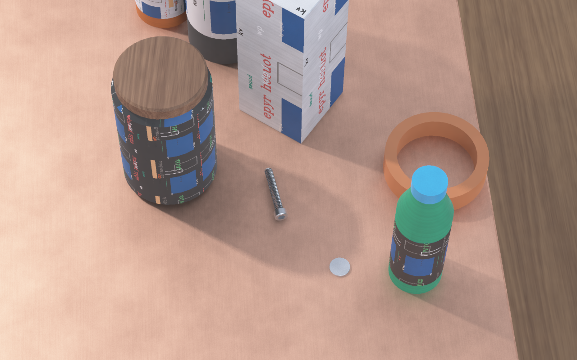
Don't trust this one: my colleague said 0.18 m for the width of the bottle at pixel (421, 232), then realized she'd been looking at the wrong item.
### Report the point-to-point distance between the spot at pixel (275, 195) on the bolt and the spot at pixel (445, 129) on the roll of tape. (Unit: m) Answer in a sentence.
That's roughly 0.18 m.

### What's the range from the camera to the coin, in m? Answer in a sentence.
It's roughly 1.34 m from the lens.

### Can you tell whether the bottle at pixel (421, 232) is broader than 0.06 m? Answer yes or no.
no

